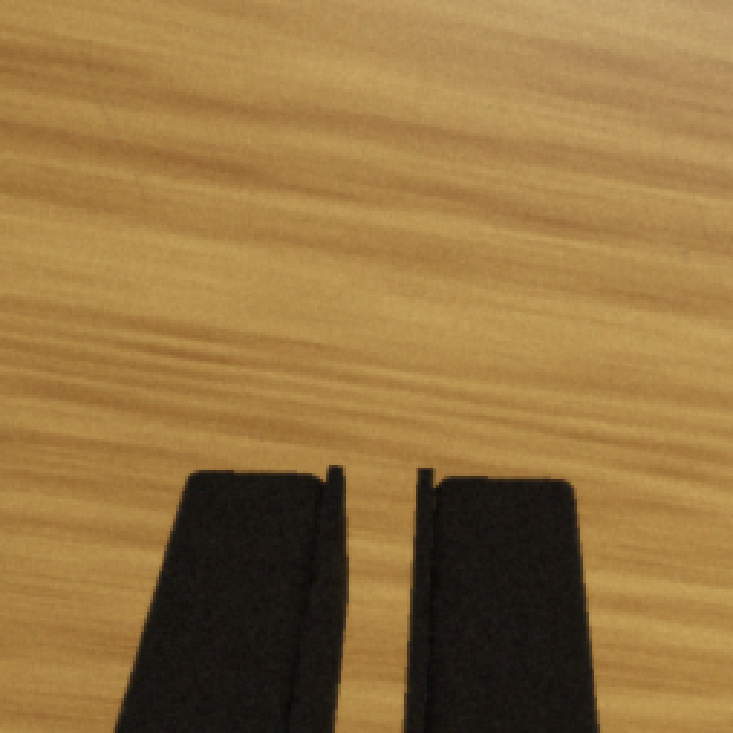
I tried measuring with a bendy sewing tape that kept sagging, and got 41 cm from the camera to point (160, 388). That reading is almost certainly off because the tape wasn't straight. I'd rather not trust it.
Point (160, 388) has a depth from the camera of 33 cm.
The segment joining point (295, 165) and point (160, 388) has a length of 8 cm.
